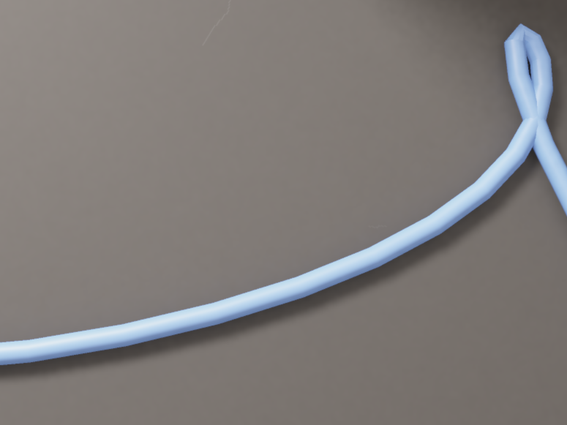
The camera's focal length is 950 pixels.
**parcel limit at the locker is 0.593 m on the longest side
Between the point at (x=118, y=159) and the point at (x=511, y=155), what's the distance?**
~0.101 m

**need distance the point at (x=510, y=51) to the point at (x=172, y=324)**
~0.114 m

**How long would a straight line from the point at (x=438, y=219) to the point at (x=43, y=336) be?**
~0.103 m

